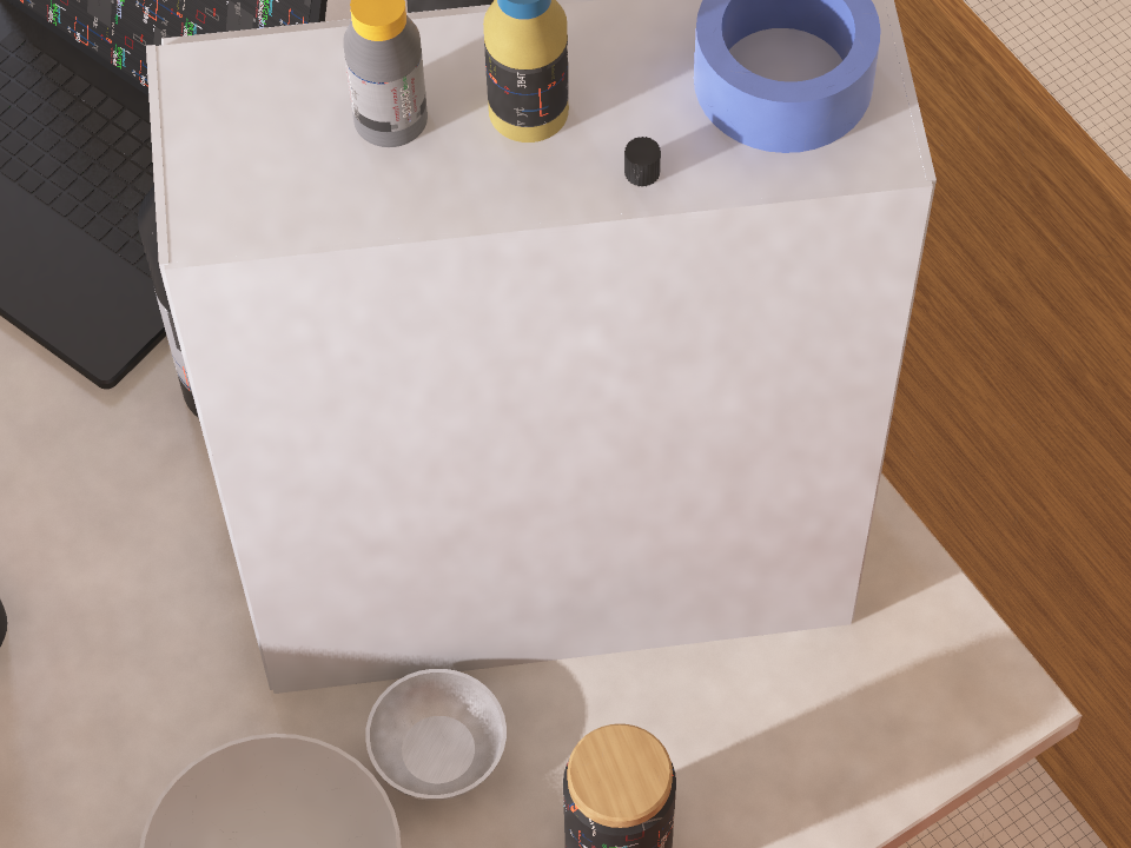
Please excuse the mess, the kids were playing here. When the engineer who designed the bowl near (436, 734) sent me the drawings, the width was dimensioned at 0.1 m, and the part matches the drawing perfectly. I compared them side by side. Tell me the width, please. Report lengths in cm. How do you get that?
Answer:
Physical size = 10.0 cm (given)
So the width is 10.0 cm.
